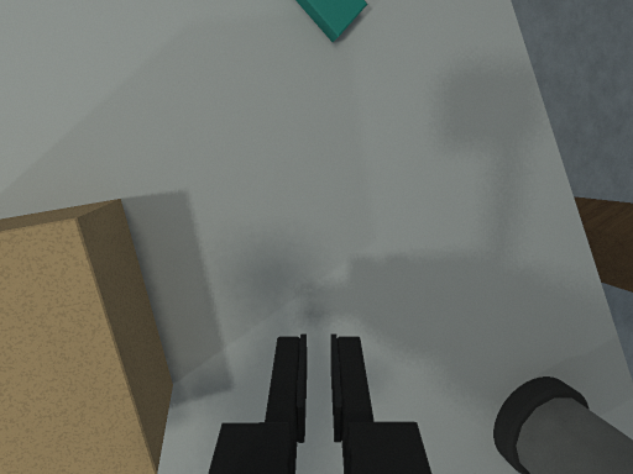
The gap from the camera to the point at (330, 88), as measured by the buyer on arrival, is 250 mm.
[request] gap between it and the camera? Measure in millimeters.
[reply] That's 250 mm.
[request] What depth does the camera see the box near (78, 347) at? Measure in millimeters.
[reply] The camera is 166 mm from the box near (78, 347).
